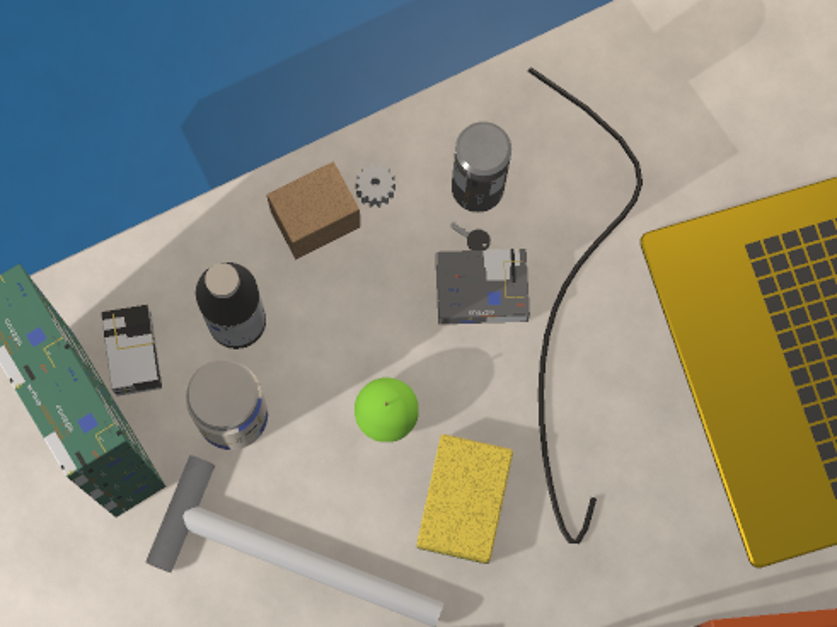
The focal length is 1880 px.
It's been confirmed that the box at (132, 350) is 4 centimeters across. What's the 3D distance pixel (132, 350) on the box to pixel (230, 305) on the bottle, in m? 0.13 m
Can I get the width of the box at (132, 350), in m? 0.04 m
